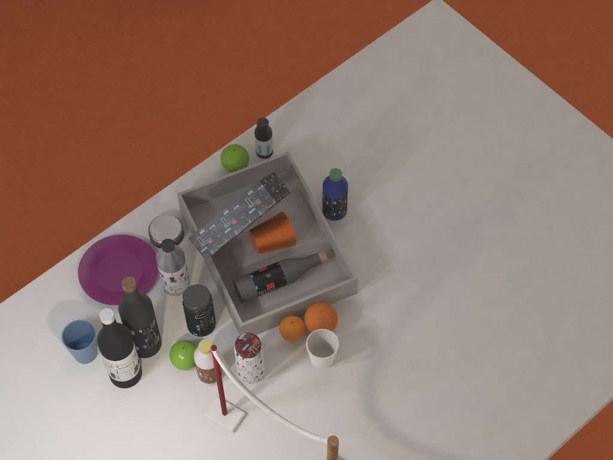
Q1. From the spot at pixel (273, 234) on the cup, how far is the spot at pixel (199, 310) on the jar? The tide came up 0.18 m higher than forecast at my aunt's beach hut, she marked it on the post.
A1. Estimated: 0.29 m.

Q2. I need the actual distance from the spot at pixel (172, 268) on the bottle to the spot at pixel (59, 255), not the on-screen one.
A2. The distance is about 1.33 m.

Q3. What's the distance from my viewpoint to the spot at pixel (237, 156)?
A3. Somewhere near 3.04 m.

